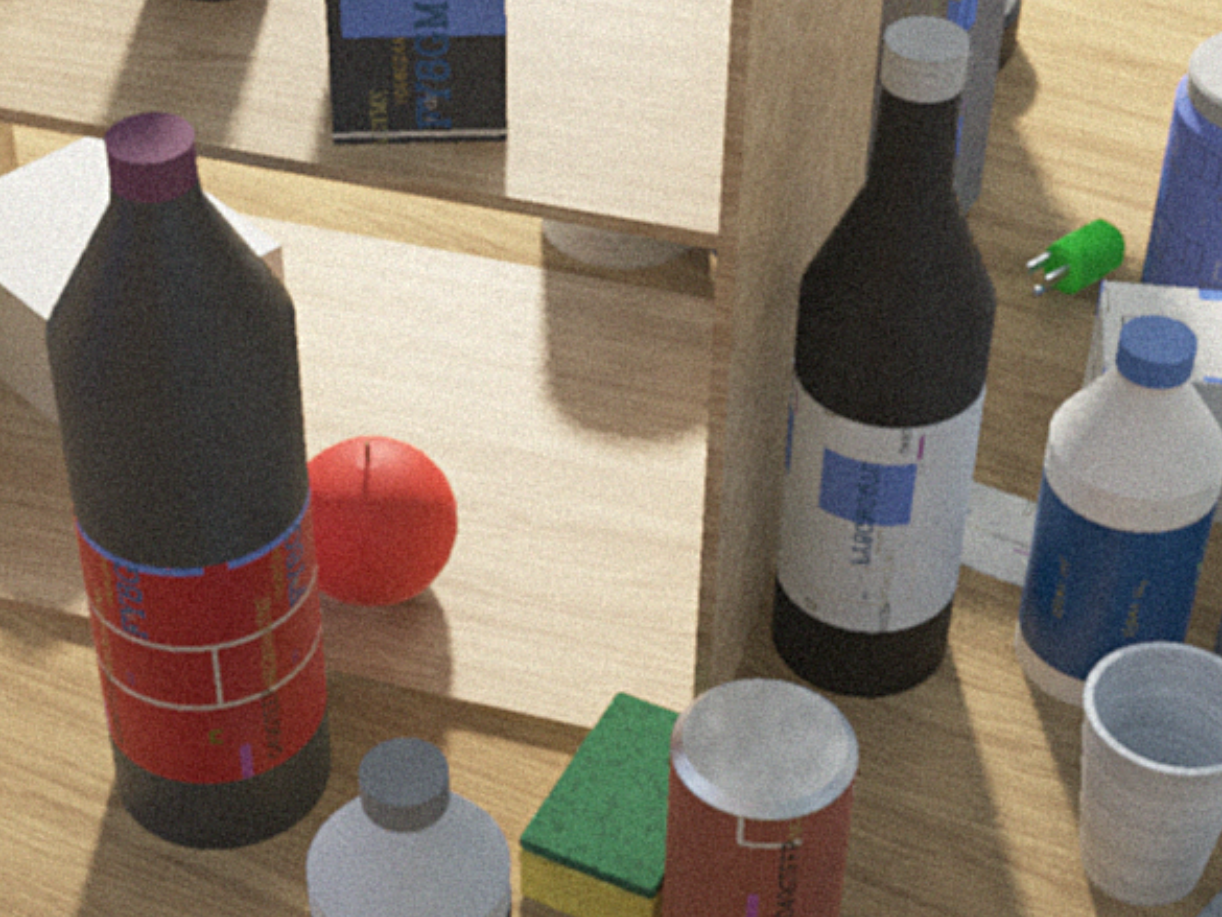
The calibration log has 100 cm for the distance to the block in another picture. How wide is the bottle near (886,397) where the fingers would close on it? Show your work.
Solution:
Distance ≈ 100.1 cm
Opposite edges: (793, 348), (987, 365)
Span in pixels = √((987 − 793)² + (365 − 348)²) = 195 px
Focal length ≈ 2600 px
Real span = distance × span in pixels ÷ focal length = 100.1 × 195 ÷ 2600 = 7.5 cm
